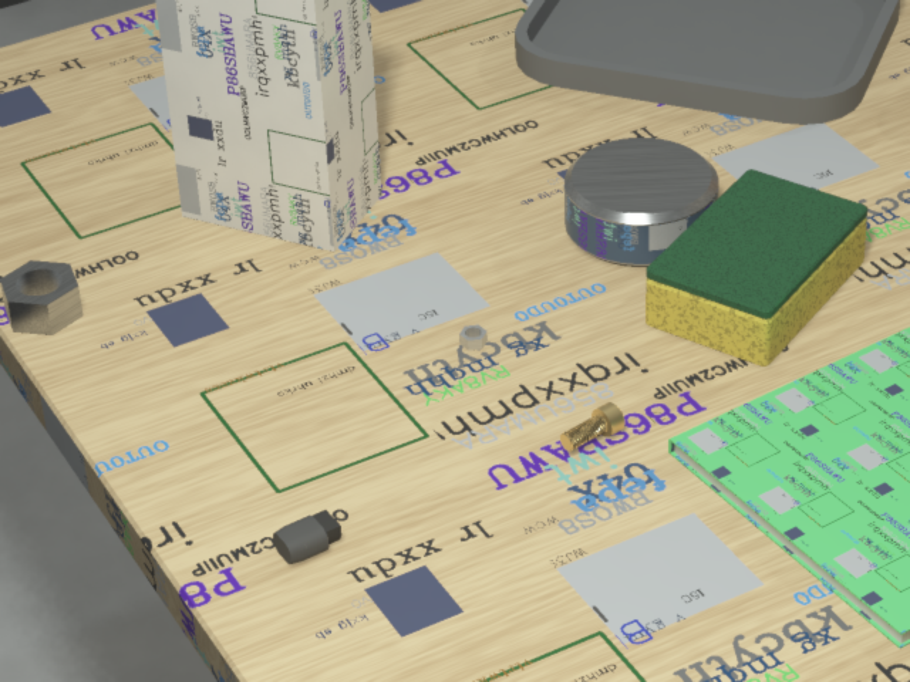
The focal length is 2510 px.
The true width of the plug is 0.7 in.
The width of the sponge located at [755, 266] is 3.2 in.
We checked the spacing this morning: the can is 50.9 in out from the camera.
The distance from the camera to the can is 50.9 in.
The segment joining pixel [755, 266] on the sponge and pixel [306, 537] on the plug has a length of 10.8 in.
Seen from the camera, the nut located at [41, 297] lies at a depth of 49.8 in.
